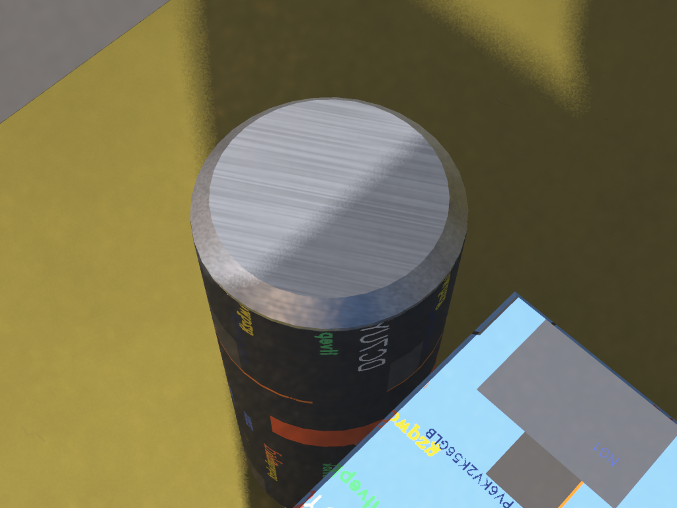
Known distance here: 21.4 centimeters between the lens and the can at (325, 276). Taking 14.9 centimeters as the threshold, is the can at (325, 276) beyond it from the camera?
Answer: yes
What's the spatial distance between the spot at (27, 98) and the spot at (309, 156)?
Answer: around 152.7 centimeters
